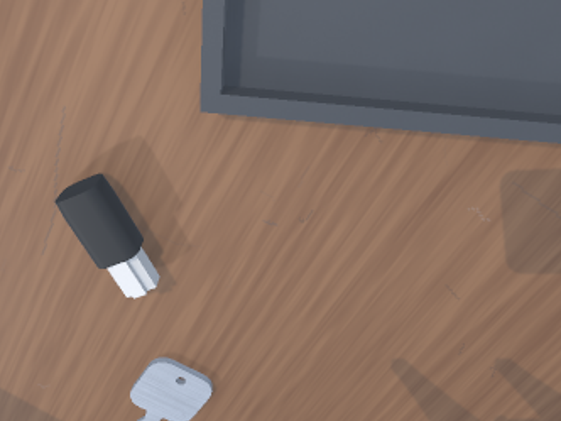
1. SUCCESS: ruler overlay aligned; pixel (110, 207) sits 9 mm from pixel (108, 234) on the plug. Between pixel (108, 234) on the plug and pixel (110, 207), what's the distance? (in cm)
0.9
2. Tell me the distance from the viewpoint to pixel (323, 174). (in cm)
19.7
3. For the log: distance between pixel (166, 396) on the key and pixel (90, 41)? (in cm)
14.4
